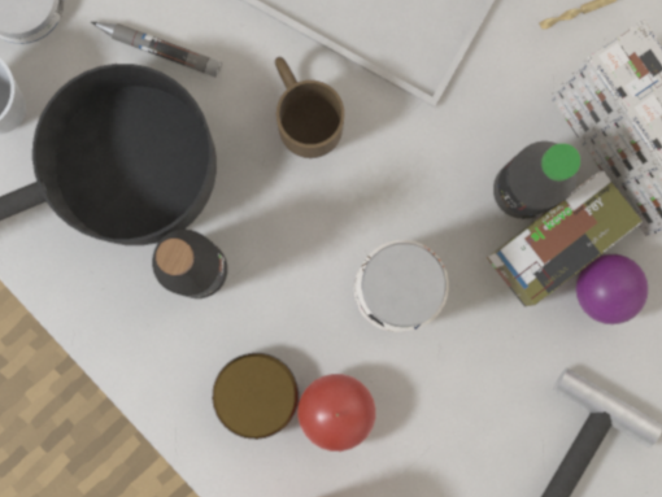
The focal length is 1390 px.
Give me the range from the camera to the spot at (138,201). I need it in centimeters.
139.3
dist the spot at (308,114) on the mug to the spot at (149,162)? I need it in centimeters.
16.7
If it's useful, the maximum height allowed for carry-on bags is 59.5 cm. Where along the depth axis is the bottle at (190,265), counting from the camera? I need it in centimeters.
116.7
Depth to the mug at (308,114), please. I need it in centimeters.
139.9
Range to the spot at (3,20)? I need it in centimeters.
137.2
